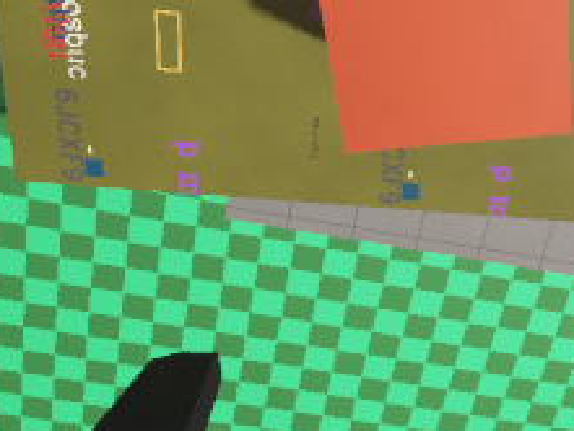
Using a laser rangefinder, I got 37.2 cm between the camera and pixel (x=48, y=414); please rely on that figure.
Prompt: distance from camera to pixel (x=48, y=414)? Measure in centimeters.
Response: 37.2

